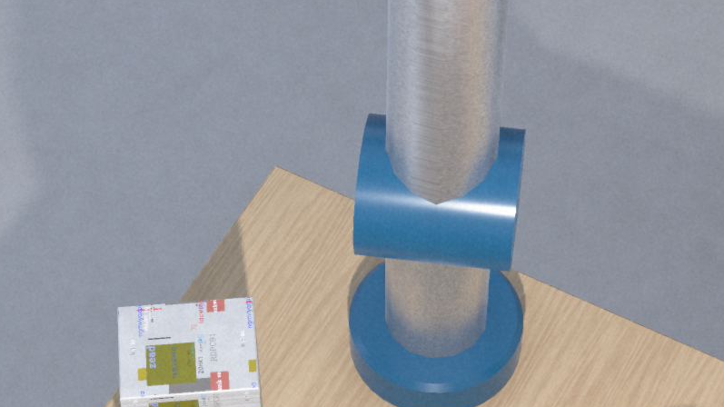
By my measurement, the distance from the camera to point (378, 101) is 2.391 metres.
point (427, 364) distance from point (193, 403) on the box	0.182 metres
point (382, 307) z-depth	1.402 metres
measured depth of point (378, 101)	2.391 metres
